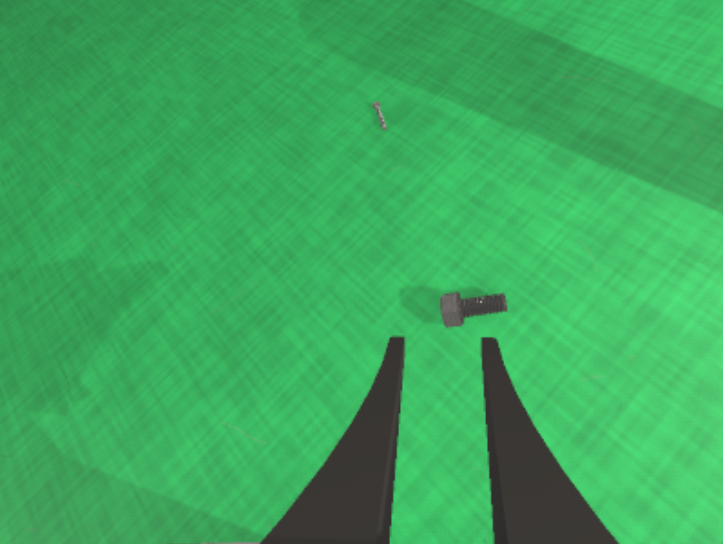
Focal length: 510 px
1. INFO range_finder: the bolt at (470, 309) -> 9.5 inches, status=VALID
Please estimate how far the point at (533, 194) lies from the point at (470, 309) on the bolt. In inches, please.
Around 3 inches
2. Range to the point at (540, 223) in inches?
Around 10.1 inches
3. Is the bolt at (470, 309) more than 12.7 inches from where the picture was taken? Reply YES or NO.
NO
